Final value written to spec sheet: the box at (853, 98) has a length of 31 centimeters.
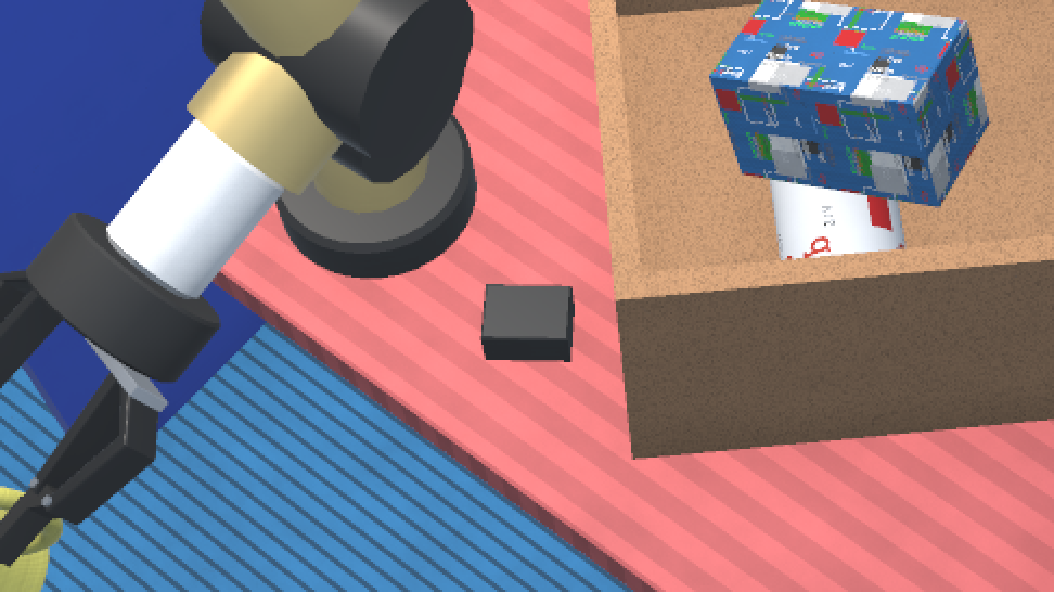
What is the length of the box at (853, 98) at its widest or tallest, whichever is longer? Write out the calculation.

True size = 31.0 cm (given)
So the length is 31.0 cm.
